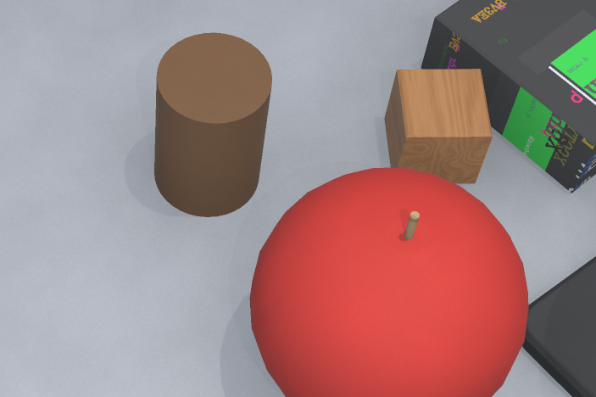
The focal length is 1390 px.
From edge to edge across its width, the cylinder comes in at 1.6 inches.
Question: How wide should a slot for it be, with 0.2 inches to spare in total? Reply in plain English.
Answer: Going by the figure you gave, it's 1.8 inches.

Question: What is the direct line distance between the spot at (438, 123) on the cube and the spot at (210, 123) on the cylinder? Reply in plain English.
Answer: The direct distance between the spot at (438, 123) on the cube and the spot at (210, 123) on the cylinder works out to 3.7 inches.

